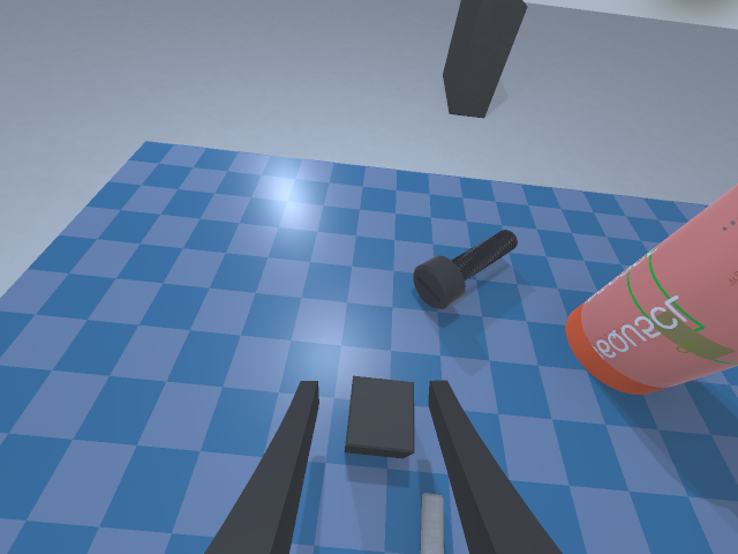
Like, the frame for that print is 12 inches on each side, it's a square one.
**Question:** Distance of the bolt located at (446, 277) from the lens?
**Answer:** 6.6 inches.

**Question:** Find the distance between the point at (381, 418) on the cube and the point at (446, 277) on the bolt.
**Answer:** 3.2 inches.

